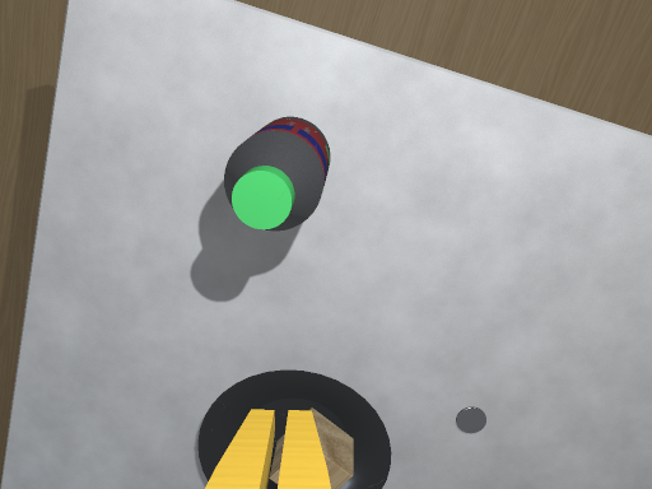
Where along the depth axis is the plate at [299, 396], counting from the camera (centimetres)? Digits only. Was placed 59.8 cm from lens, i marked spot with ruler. 59.8
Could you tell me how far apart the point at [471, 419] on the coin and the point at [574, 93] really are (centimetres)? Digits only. 119.4
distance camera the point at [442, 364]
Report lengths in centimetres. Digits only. 58.4
